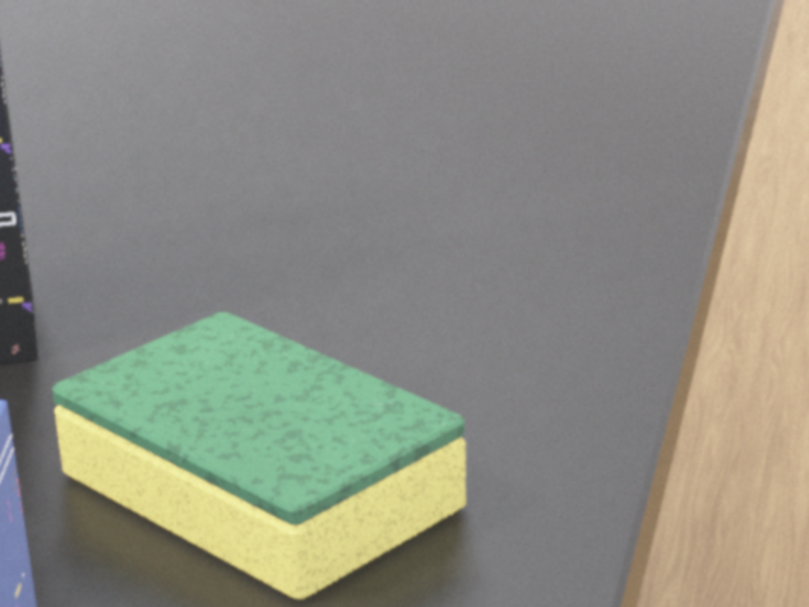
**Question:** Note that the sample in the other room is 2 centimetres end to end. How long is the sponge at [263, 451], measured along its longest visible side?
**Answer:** 11.1 centimetres

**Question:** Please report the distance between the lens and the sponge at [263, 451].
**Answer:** 54.8 centimetres

